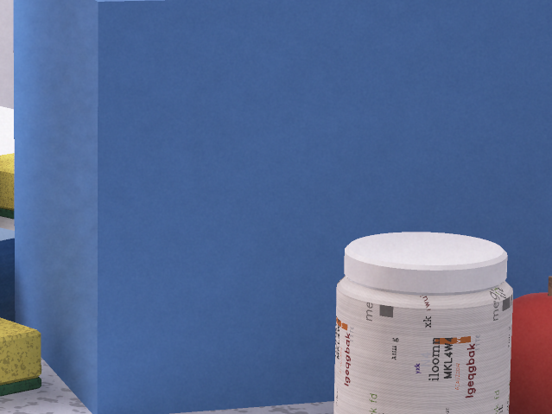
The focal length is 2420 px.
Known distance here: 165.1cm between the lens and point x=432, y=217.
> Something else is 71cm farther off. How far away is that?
236.1cm.
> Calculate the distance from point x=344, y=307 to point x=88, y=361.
Approximately 21.8cm.
